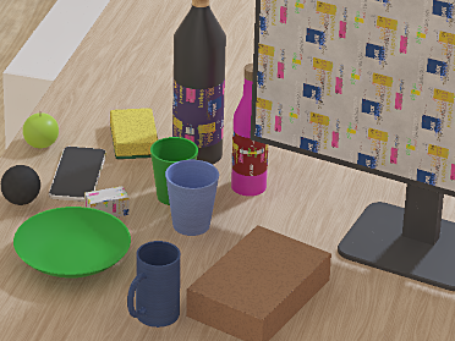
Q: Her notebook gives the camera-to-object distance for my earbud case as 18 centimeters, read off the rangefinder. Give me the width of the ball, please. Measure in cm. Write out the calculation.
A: Distance from the camera ≈ 292.3 cm
Edges: (0, 185), (39, 185)
Span in pixels = 39 − 0 = 39 px
Focal length ≈ 1780 px
Physical span = distance from the camera × span in pixels / focal length = 292.3 × 39 / 1780 = 6.4 cm
